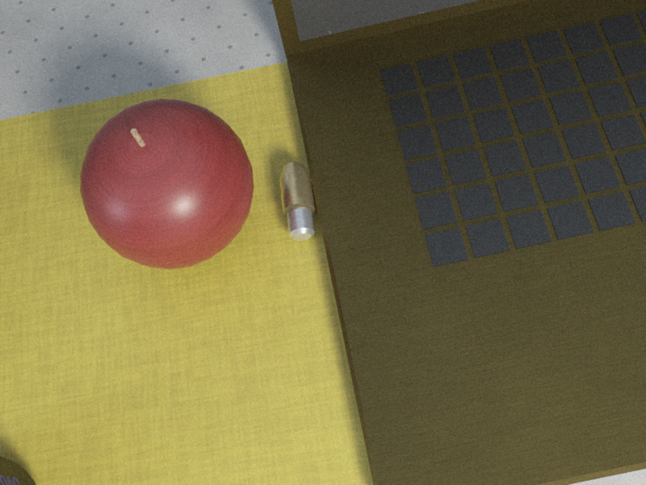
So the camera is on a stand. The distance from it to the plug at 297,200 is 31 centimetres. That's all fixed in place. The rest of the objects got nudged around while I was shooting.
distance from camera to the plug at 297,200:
31 centimetres
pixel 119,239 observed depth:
27.7 centimetres
